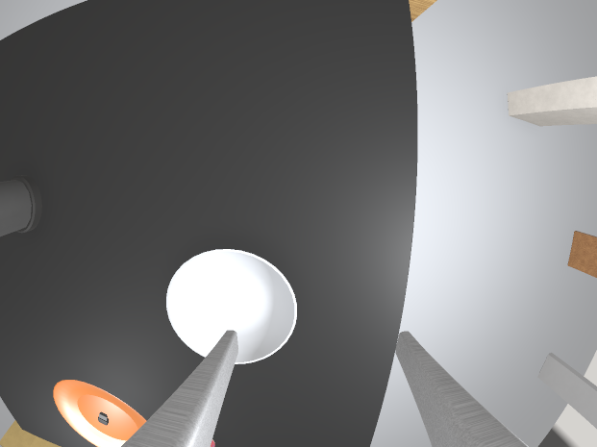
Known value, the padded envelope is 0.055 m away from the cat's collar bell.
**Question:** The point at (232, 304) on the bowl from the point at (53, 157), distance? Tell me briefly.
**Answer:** Approximately 0.346 m.

